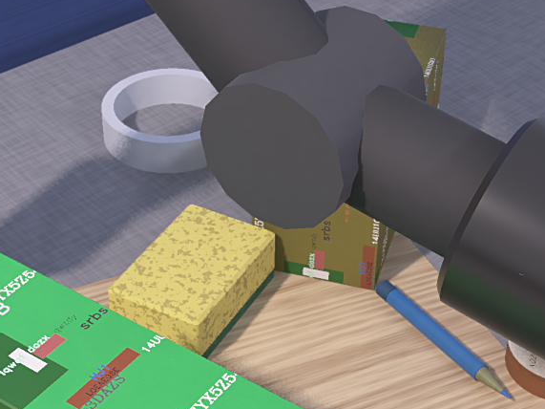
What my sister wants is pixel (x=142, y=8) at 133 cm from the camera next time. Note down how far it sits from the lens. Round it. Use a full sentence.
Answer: Relative to the camera, pixel (x=142, y=8) sits at a depth of 119 cm.
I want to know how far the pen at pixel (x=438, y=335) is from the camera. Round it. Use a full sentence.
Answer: The pen at pixel (x=438, y=335) is at a depth of 72 cm.
